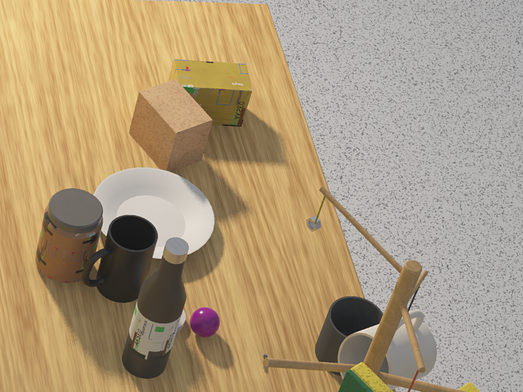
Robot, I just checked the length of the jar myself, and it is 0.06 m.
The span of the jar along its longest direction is 0.06 m.
